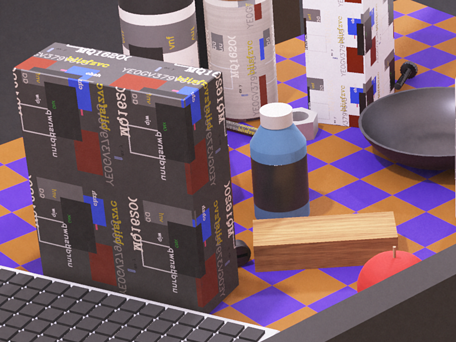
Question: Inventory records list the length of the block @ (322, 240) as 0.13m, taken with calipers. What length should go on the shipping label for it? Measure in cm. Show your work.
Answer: Physical size ≈ 13.0 cm, as given
No estimate is needed, so the answer is 13.0 cm.
